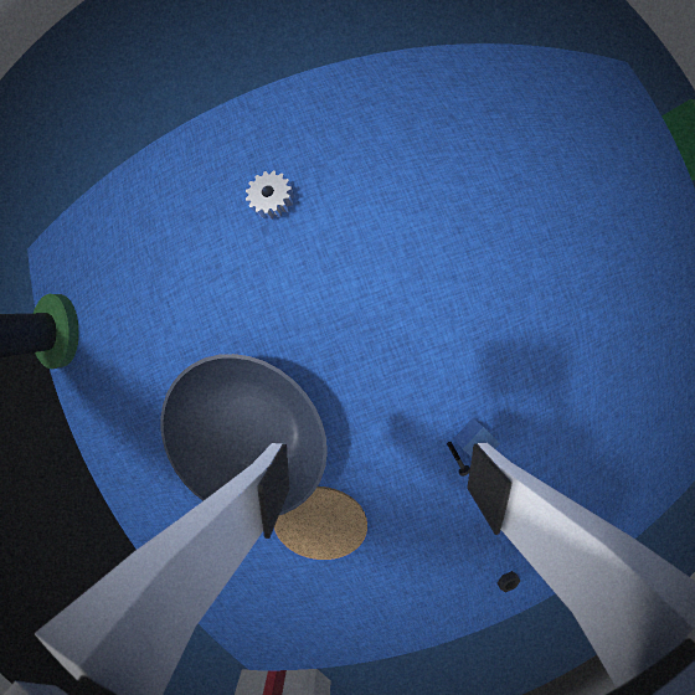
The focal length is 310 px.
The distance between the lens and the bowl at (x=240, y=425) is 272 mm.
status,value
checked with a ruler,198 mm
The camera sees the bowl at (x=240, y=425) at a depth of 198 mm.
